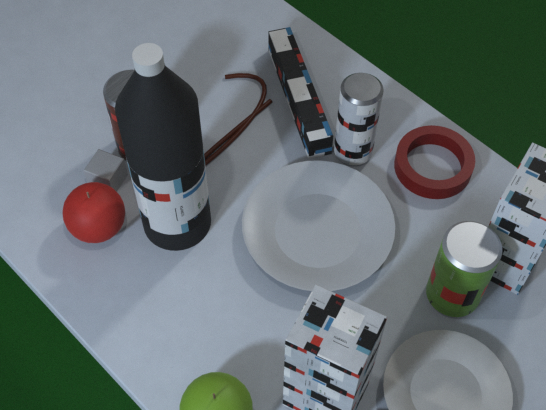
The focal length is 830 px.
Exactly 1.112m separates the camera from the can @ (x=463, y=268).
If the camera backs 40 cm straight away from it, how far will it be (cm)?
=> 151.2 cm
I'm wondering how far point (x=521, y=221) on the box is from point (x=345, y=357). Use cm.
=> 33.6 cm
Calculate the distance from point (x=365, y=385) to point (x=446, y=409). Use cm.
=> 13.1 cm
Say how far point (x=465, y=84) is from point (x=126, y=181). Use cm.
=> 182.8 cm
